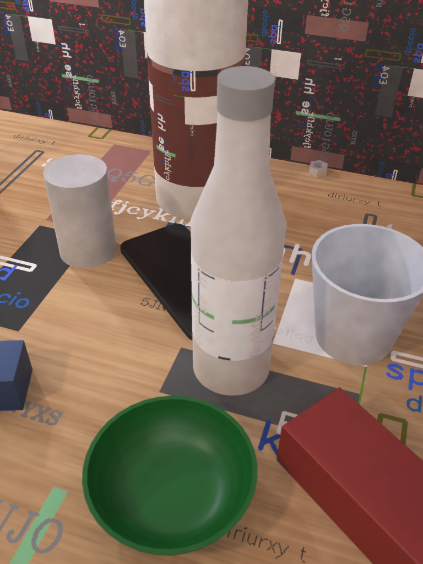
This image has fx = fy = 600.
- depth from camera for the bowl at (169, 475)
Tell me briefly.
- The bowl at (169, 475) sits about 39.1 cm away.
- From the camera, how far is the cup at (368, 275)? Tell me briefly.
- I'd say 48.7 cm.
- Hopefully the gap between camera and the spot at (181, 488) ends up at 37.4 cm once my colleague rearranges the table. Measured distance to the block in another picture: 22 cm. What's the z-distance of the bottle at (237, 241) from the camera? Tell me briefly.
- 34.9 cm or so.
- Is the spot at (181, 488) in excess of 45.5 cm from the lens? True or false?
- False.
